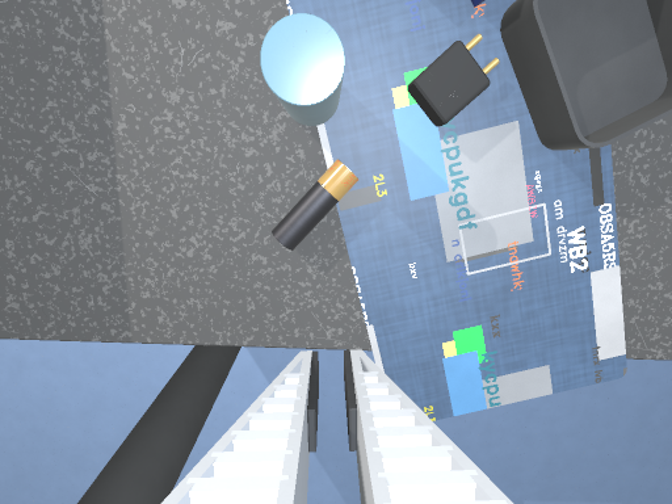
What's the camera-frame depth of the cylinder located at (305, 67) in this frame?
17 centimetres.

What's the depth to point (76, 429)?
126.3 centimetres.

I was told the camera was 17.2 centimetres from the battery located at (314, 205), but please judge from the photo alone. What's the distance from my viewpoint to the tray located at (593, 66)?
25.2 centimetres.

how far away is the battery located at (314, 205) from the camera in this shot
25.1 centimetres.

